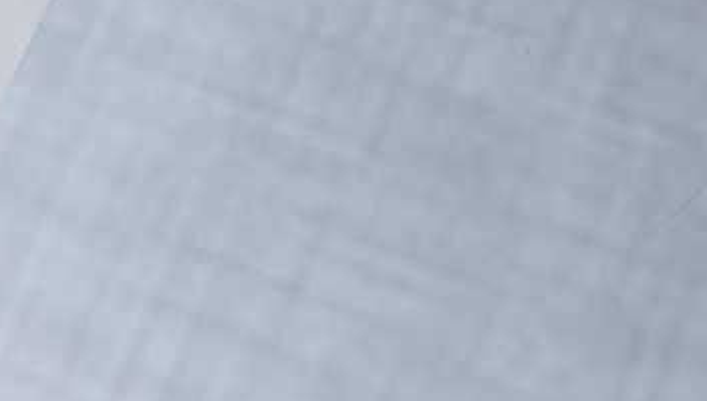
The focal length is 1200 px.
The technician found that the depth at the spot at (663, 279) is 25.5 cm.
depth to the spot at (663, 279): 25.5 cm
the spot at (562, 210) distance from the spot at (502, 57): 3.7 cm
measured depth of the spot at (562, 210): 25.9 cm
